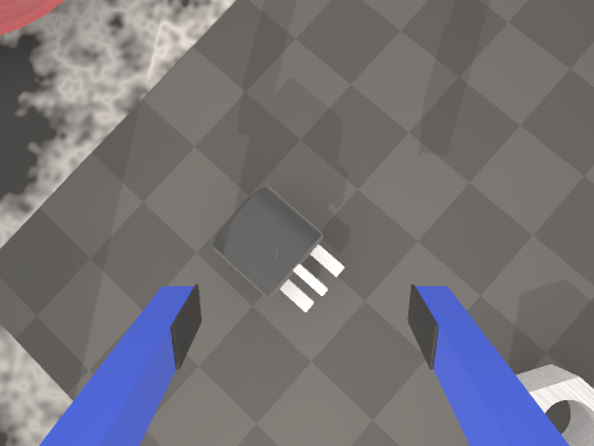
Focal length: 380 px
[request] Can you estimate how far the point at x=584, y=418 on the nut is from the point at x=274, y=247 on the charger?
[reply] 6.1 in.
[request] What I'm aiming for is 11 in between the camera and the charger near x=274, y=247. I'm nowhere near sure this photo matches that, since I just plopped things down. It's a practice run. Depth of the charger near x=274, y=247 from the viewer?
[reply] 6.2 in.
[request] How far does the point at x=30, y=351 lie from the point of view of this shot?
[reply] 7.7 in.
